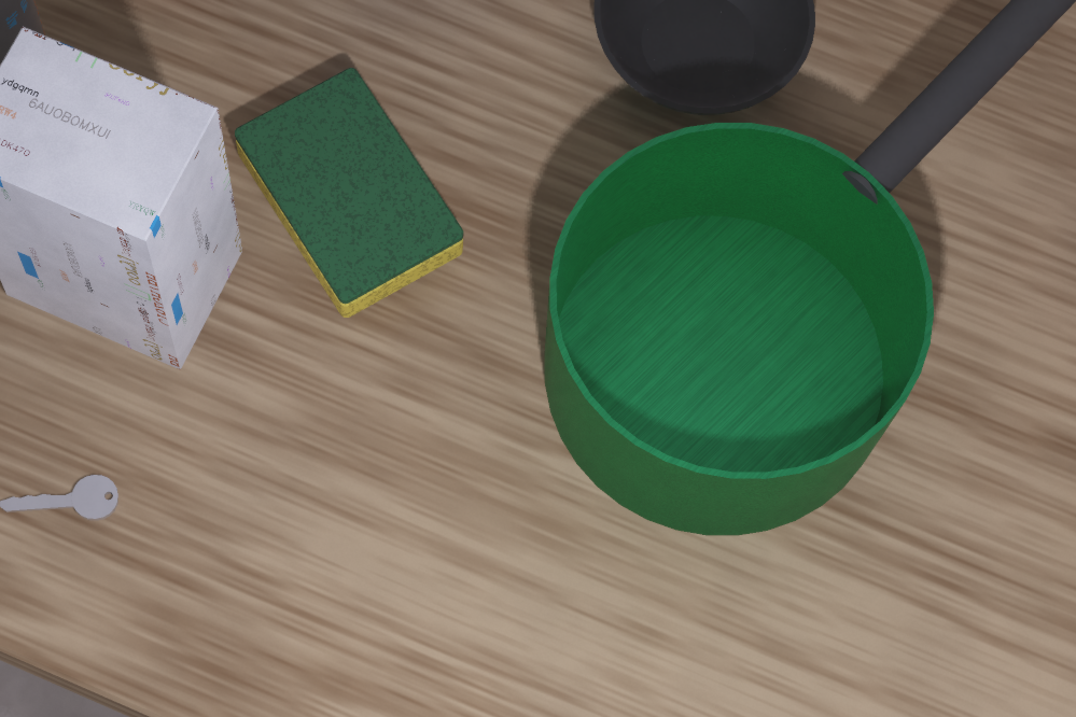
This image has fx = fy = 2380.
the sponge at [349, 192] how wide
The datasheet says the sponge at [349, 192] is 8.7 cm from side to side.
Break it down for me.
Actual span = 8.7 cm (your figure)
There's nothing to calculate: the width is 8.7 cm.
